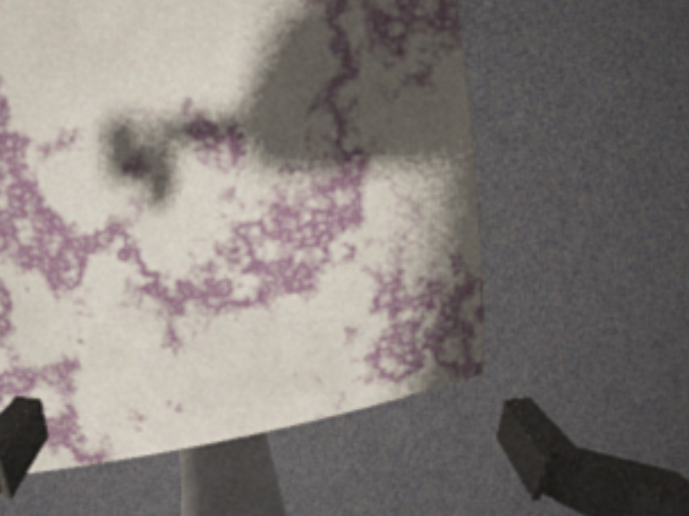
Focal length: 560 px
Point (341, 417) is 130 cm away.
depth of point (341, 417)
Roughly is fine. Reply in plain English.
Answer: Point (341, 417) has a depth from the camera of 130 cm.
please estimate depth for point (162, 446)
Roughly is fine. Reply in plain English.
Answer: Point (162, 446) has a depth from the camera of 23 cm.
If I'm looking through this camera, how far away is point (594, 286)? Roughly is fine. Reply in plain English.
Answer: Seen from the camera, point (594, 286) lies at a depth of 140 cm.
